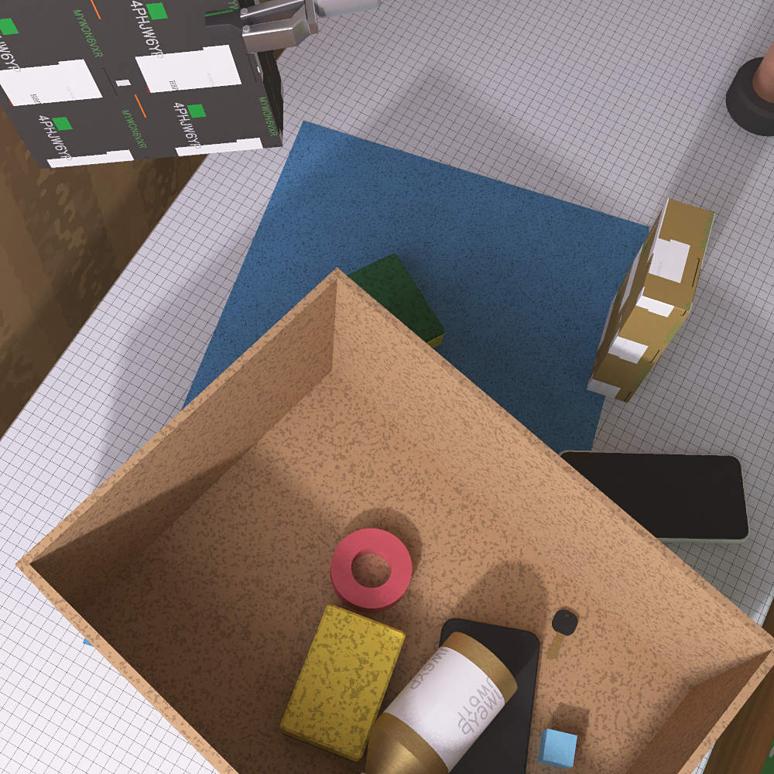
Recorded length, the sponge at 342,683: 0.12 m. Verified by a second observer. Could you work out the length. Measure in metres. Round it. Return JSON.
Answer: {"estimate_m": 0.12}
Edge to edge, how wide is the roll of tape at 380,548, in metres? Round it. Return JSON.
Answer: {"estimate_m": 0.08}
